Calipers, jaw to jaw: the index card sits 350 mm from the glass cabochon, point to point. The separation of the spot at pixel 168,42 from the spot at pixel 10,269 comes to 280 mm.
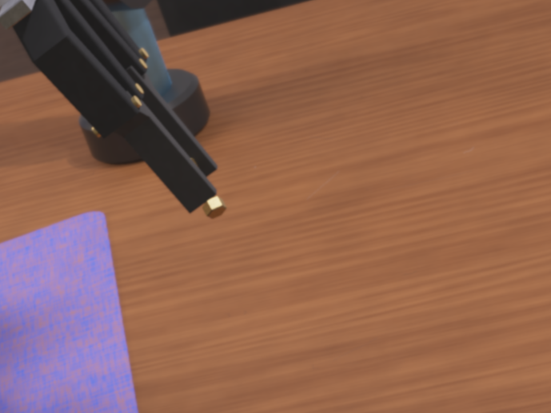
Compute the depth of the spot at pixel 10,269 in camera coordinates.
945 mm.
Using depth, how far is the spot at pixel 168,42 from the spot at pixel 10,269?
It comes to 280 mm.
